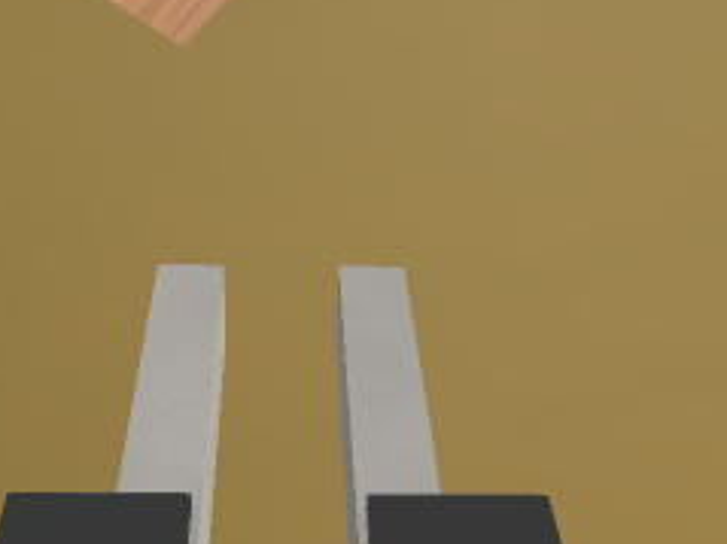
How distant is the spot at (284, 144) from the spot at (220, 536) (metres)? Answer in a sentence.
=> The distance from the spot at (220, 536) to the spot at (284, 144) is 0.3 m.
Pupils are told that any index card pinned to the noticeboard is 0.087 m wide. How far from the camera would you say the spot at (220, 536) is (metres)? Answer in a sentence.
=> In camera coordinates, the spot at (220, 536) has a depth of 0.536 m.
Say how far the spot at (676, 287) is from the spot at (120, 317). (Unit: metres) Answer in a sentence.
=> The direct distance between the spot at (676, 287) and the spot at (120, 317) works out to 0.209 m.
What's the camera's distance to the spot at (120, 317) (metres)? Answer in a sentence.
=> The spot at (120, 317) is at a depth of 0.376 m.
